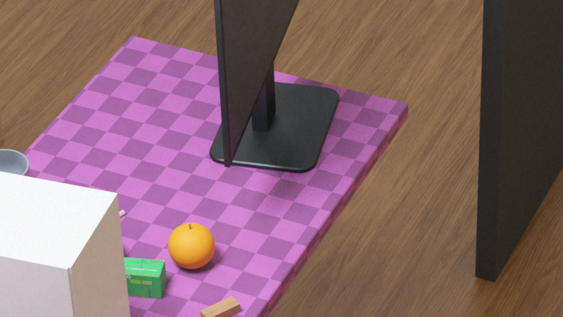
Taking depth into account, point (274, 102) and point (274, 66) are 166 cm apart.
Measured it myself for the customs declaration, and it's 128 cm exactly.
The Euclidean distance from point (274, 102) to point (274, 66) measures 128 cm.
